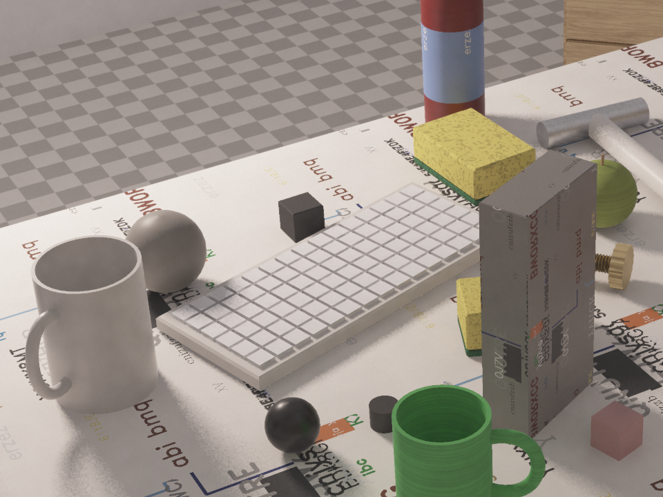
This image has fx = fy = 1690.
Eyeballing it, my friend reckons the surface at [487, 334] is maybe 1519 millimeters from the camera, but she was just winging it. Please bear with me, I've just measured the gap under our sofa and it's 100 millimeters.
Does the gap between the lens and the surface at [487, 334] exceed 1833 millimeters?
No.
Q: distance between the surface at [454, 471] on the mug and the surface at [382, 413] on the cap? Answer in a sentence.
I get 137 millimeters.
